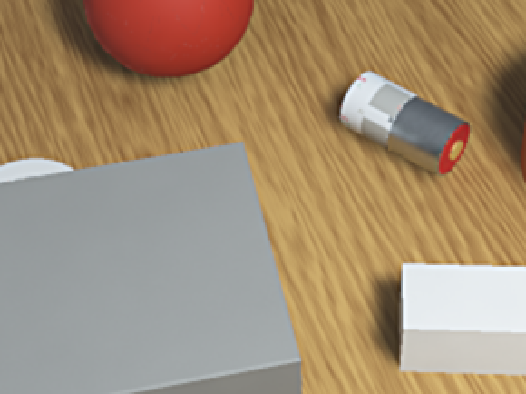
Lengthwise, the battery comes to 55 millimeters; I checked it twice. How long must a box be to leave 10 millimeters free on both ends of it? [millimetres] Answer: 75 millimeters.
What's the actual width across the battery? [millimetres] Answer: Approx. 25 millimeters.
